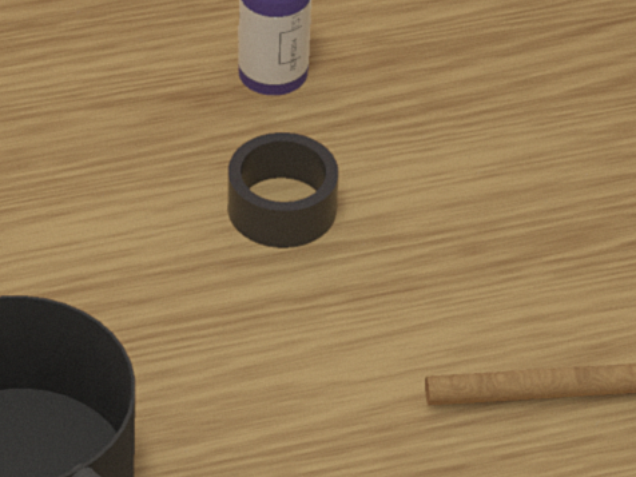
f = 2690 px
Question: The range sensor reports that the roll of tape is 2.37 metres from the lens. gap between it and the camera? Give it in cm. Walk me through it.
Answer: Depth = 237.0 cm (as stated)
Answer: 237.0 cm
